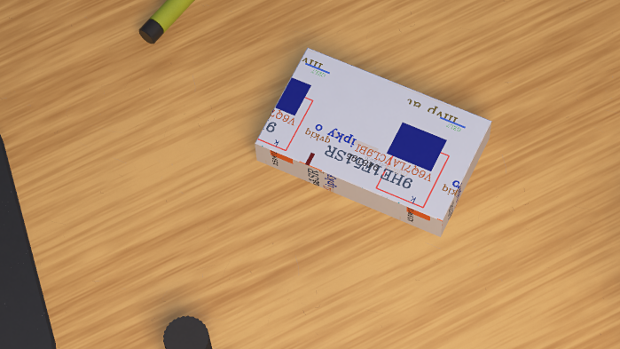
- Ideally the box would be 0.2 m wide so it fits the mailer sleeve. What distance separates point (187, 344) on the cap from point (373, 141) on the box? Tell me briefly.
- About 0.204 m, straight-line.
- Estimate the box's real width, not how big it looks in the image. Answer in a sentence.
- I'd put it at 0.093 m.
